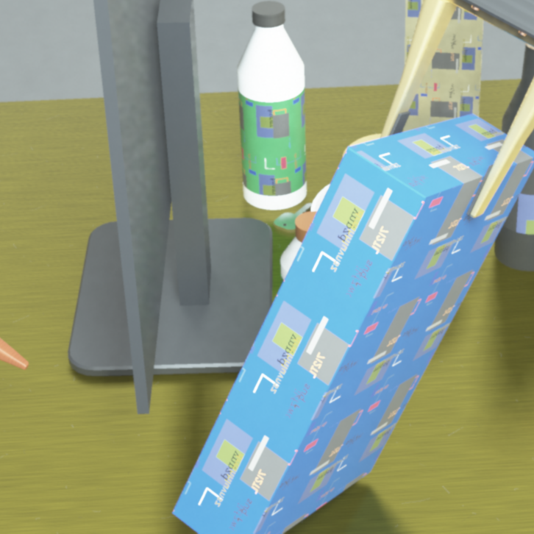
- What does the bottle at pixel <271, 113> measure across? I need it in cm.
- 6 cm.
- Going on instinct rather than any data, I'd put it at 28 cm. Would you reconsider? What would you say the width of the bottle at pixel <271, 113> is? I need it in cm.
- 6 cm.
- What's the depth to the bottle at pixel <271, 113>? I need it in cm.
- 138.2 cm.
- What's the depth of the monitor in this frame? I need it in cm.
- 113.8 cm.
